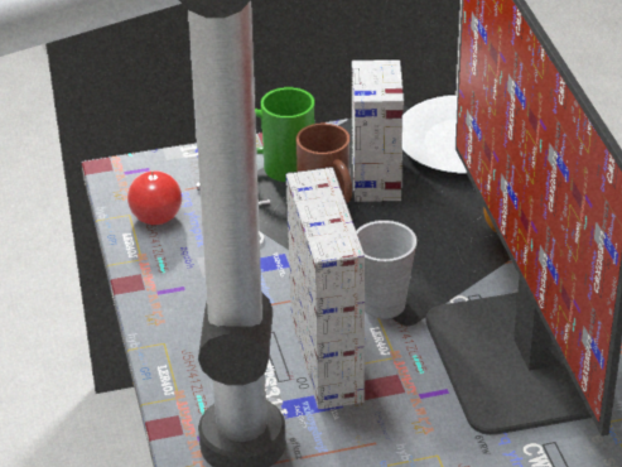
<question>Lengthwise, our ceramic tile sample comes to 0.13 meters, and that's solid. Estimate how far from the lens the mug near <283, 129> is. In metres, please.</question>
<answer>I'd say 2.13 meters.</answer>
